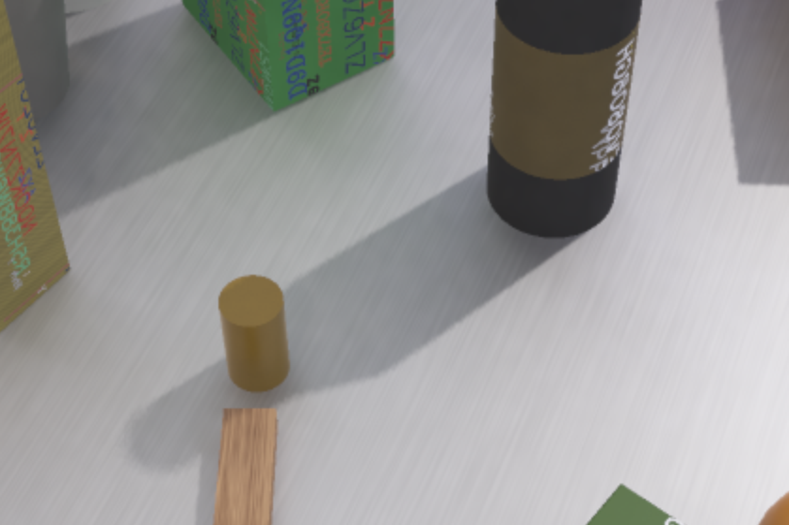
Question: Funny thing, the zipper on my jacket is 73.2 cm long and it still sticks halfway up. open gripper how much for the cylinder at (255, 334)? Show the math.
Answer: Distance from the camera ≈ 67.4 cm
Edges: (223, 336), (285, 330)
Size in pixels = √((285 − 223)² + (336 − 330)²) = 62 px
Focal length ≈ 1670 px
True size = distance from the camera × size in pixels / focal length = 67.4 × 62 / 1670 = 2.5 cm
